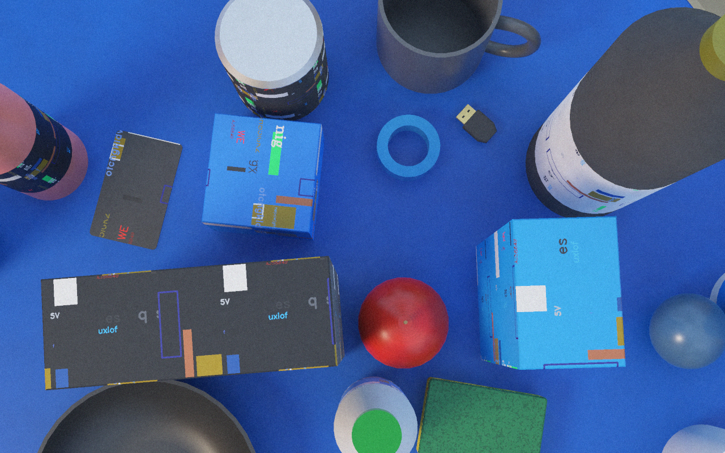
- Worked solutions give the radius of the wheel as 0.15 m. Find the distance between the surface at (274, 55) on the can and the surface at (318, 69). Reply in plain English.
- As the crow flies, the surface at (274, 55) on the can to the surface at (318, 69) is 0.039 m.
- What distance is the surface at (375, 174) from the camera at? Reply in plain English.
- The surface at (375, 174) sits 0.718 m from the camera.
